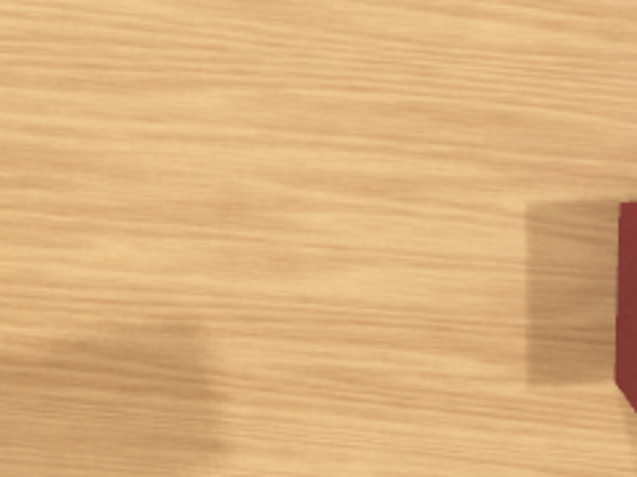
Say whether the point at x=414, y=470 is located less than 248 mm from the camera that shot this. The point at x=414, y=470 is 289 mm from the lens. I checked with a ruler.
No.

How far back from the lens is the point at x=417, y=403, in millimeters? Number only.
282

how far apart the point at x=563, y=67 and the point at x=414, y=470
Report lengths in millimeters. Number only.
121

